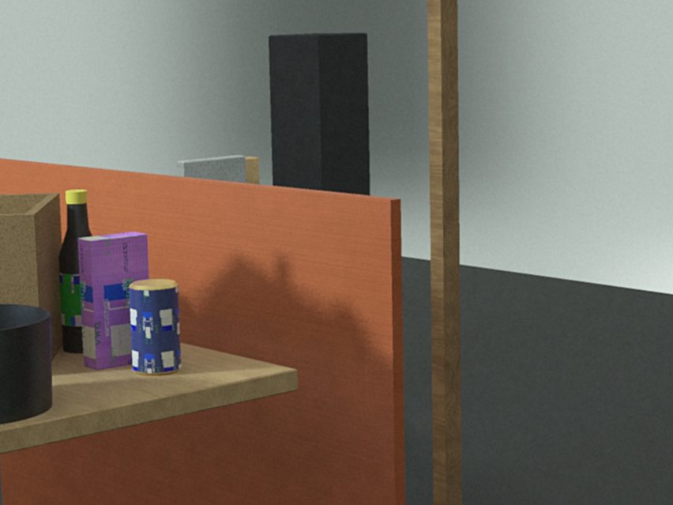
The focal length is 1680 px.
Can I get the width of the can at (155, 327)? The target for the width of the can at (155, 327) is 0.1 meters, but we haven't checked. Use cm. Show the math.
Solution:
Depth ≈ 224.9 cm
Edges: (131, 328), (179, 326)
Size in pixels = √((179 - 131)² + (328 - 326)²) = 48 px
Real size = depth × size in pixels / focal length = 224.9 × 48 / 1680 = 6.4 cm
